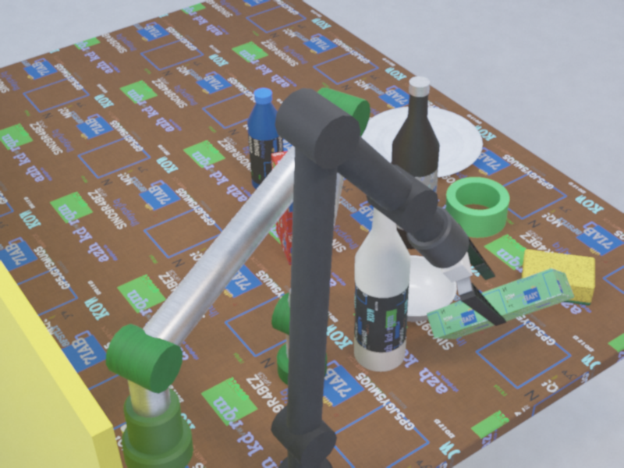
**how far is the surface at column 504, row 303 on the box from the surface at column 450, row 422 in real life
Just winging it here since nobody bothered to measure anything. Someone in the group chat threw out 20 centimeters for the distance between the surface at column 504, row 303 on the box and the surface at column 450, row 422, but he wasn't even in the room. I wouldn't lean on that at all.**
~18.8 centimeters

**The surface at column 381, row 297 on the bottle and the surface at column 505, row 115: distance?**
~220.8 centimeters

